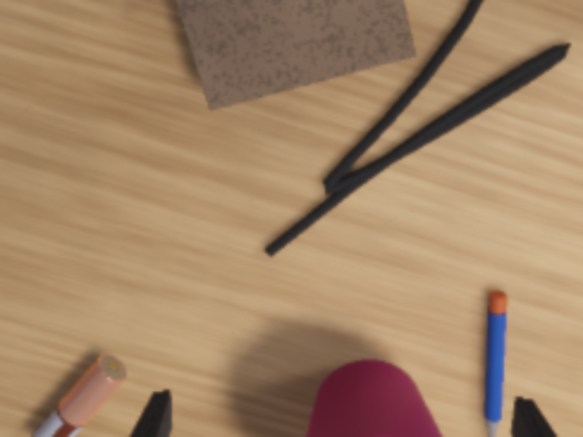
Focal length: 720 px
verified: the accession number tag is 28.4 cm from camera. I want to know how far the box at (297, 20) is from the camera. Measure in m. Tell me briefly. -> Roughly 0.301 metres.
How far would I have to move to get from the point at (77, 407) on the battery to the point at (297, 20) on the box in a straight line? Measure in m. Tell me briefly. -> It's about 0.235 metres.
